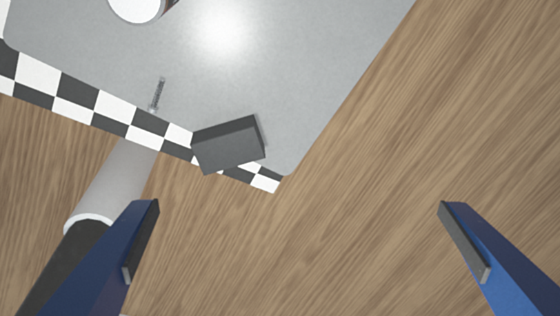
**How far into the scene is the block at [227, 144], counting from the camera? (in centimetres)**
50.6 centimeters

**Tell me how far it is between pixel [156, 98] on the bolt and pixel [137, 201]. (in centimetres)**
42.6 centimeters

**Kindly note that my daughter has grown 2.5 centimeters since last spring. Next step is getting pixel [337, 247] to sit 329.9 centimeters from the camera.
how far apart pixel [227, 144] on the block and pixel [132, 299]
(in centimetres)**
138.4 centimeters

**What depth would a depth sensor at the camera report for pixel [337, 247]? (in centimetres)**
154.7 centimeters

